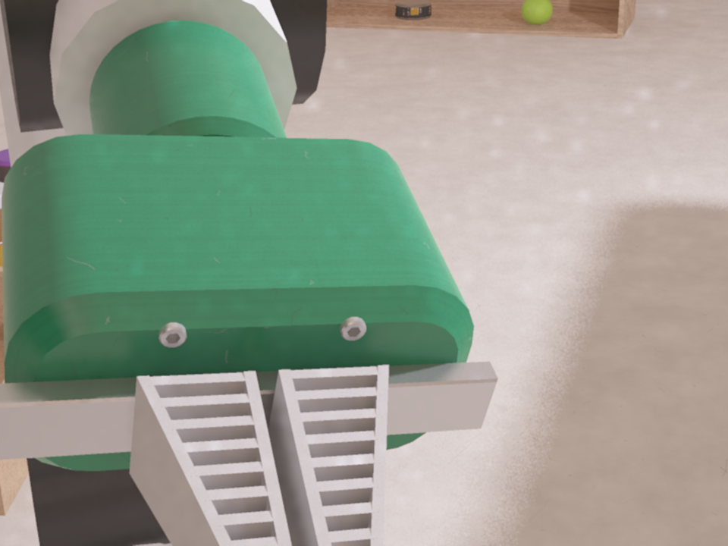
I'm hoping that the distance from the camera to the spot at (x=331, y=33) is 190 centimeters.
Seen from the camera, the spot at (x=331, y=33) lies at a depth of 253 centimeters.
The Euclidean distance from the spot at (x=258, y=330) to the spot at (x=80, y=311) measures 3 centimeters.
